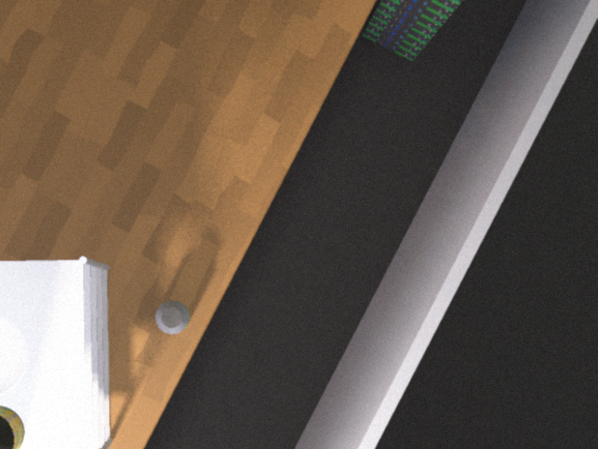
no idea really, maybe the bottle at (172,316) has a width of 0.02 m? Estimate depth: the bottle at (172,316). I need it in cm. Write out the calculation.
True size ≈ 4.8 cm
Endpoints: (156, 317), (188, 317)
Size in the image = 188 − 156 = 32 px
Focal length ≈ 1930 px
Distance = focal length × true size ÷ size in the image = 1930 × 4.8 ÷ 32 = 289.5 cm
